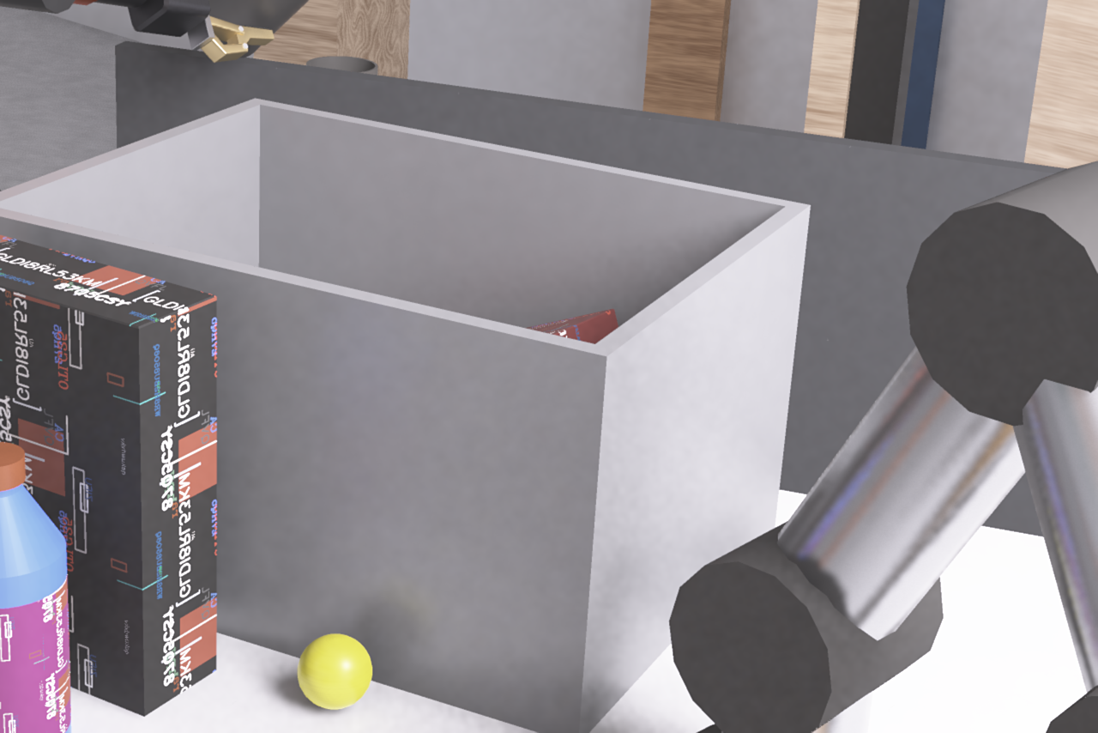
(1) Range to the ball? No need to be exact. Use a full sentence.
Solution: The z-distance from the camera to the ball is 110 cm.
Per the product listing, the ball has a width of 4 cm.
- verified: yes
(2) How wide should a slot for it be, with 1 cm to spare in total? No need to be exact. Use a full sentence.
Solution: That would be 5 cm.
